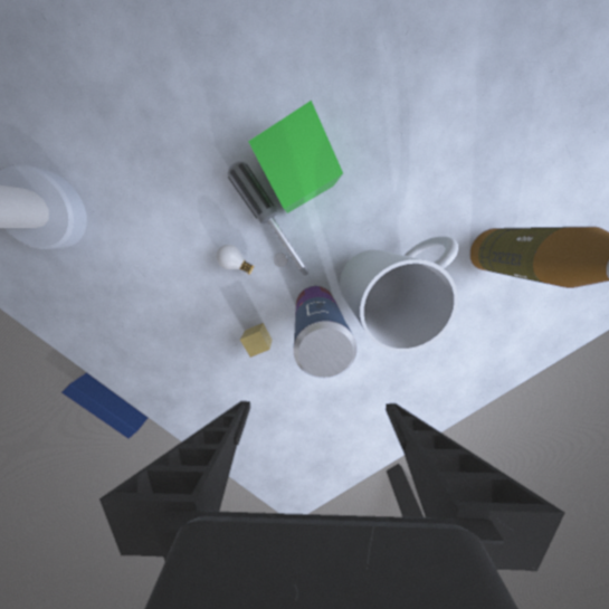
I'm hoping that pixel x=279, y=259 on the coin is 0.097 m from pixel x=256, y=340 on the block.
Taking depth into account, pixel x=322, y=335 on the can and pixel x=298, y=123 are 0.184 m apart.
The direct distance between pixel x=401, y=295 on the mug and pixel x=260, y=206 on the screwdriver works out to 0.207 m.
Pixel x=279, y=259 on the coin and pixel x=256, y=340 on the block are 0.109 m apart.
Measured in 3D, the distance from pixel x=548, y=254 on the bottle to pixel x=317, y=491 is 0.486 m.
